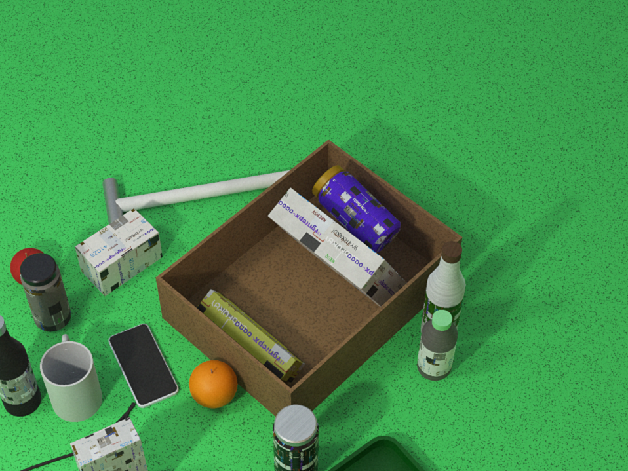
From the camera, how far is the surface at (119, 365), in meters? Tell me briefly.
Maybe 2.02 metres.
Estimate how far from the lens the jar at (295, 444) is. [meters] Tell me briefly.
Looks like 1.79 metres.
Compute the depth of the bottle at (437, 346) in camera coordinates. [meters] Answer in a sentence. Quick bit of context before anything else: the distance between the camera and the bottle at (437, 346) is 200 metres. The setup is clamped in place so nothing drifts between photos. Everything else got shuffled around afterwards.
It looks closer to 1.93 metres, so I'd double-check that 200 metres.
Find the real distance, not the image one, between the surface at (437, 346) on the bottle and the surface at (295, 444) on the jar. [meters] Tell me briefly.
Around 0.29 metres, point to point.
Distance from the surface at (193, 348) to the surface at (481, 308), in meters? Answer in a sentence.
That's roughly 0.48 metres.
